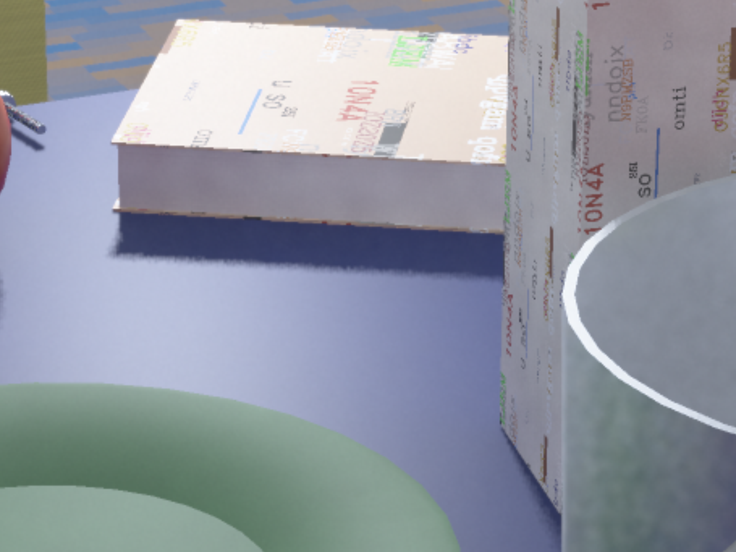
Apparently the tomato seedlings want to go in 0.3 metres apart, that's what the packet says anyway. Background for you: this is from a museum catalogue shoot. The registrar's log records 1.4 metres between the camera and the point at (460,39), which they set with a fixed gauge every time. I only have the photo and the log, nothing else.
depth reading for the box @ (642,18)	1.034 metres
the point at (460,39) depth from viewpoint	1.4 metres
